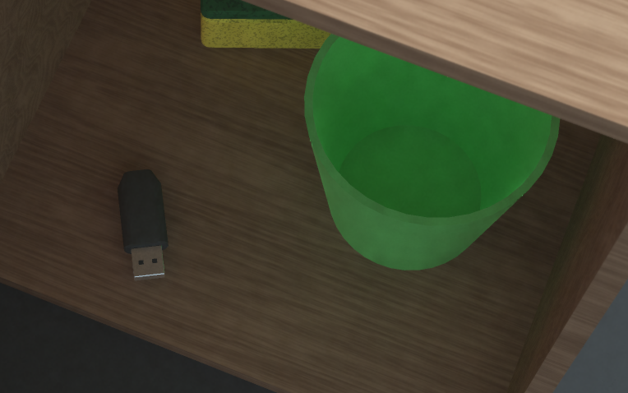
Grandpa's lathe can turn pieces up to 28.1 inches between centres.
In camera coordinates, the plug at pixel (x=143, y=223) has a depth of 27.1 inches.
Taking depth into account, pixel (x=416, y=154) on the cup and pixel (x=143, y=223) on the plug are 4.5 inches apart.
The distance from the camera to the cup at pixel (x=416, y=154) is 28 inches.
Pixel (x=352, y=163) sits 27.9 inches from the camera.
